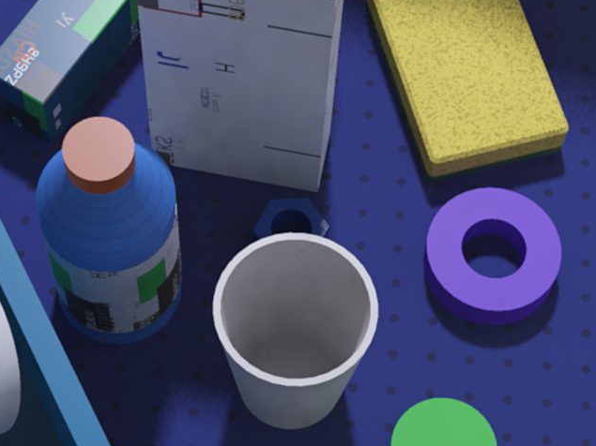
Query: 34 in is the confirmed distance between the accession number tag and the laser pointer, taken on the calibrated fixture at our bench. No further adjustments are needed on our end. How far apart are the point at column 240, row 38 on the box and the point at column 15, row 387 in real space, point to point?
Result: 7.1 in
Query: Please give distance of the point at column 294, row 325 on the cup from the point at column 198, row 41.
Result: 6.1 in
